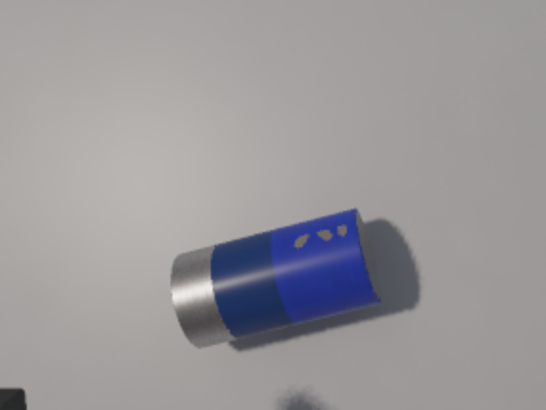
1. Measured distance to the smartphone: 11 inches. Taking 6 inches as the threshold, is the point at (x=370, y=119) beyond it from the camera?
yep
